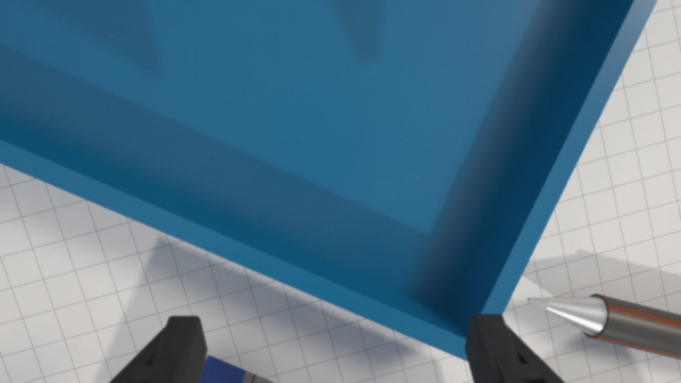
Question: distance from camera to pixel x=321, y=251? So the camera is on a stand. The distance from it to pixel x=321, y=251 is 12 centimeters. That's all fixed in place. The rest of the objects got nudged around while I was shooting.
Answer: No need to estimate: it's 12 centimeters.

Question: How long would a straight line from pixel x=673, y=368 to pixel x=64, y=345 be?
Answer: It comes to 16.3 centimeters.

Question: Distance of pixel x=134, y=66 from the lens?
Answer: 11.3 centimeters from the camera.

